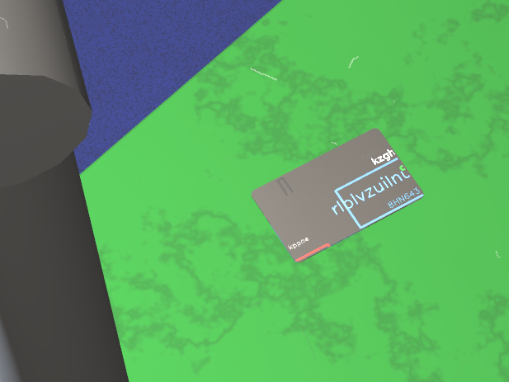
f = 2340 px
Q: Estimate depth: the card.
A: About 1.34 m.
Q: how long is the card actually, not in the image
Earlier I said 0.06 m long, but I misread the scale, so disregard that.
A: About 0.09 m.
